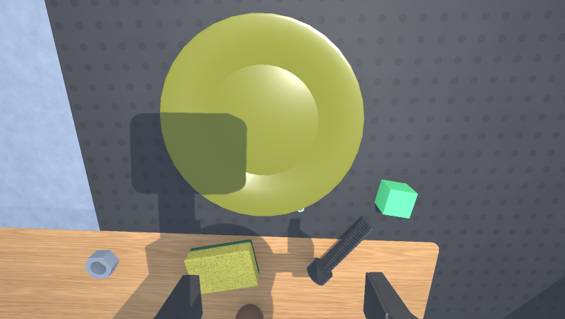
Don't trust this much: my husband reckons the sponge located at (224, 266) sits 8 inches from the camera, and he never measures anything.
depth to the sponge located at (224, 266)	13.7 inches.
